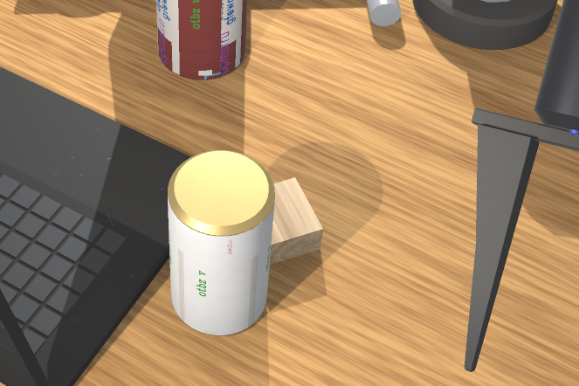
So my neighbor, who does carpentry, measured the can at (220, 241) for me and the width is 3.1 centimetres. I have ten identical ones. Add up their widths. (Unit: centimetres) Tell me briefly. It works out to 31 centimetres.
